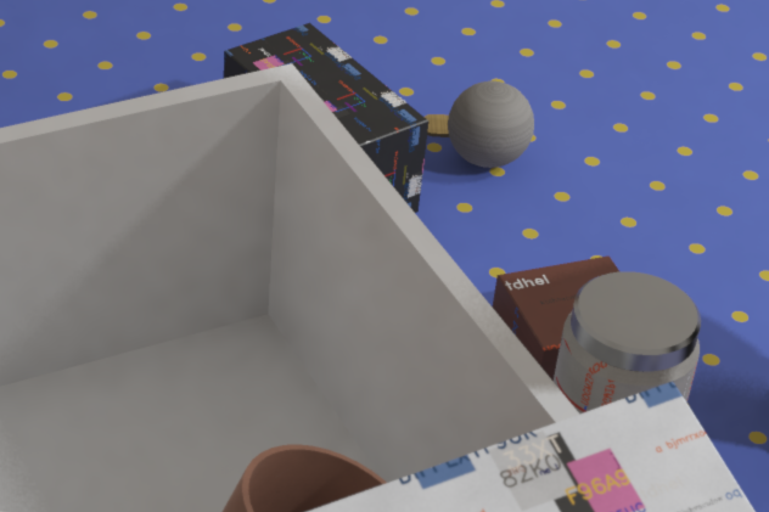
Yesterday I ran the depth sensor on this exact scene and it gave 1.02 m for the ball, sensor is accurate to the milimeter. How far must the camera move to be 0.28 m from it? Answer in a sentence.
It works out to 0.74 m.
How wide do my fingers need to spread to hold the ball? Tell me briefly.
0.05 m
